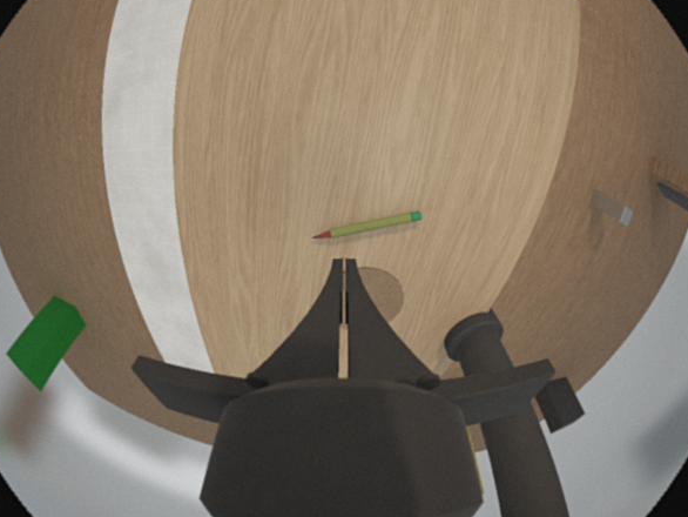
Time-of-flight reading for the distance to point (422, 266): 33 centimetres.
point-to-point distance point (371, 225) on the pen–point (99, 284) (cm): 253
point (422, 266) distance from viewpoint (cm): 33
